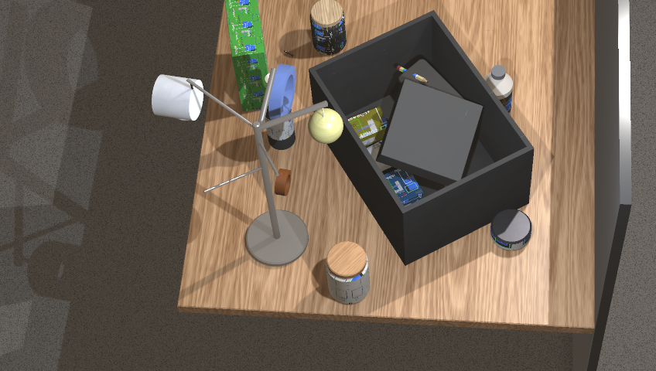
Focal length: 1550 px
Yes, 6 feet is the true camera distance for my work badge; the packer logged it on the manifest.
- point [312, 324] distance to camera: 13 feet
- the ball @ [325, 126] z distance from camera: 9 feet
